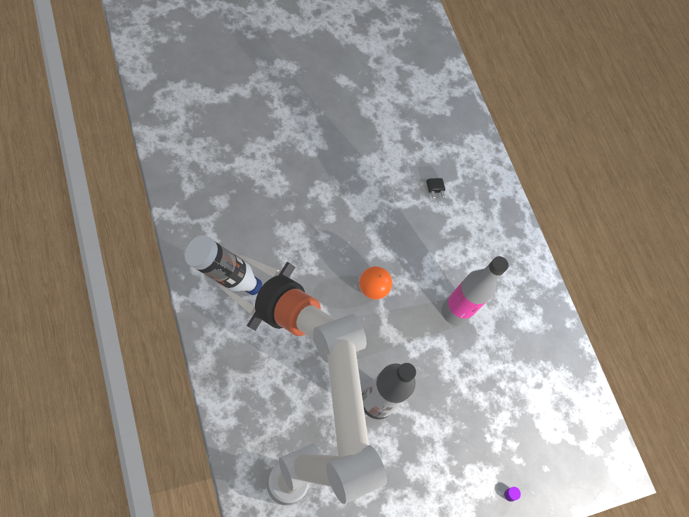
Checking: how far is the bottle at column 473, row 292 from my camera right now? approximately 143.7 cm
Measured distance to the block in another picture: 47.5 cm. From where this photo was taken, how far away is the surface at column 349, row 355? approximately 106.2 cm
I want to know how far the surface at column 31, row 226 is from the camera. approximately 237.5 cm
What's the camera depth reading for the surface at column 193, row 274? approximately 148.5 cm
